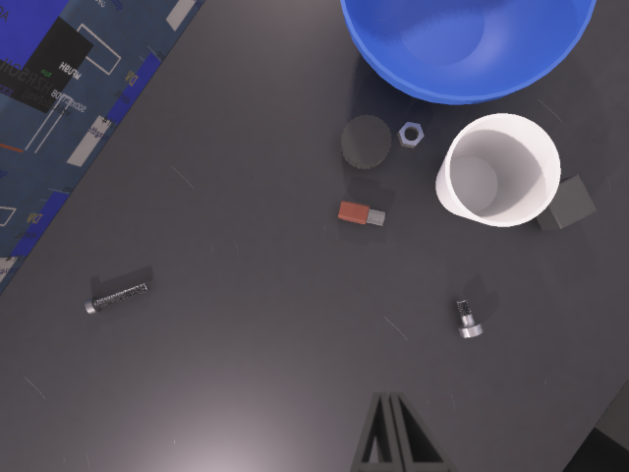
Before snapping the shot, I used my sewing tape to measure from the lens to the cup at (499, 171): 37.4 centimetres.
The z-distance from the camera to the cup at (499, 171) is 37.4 centimetres.
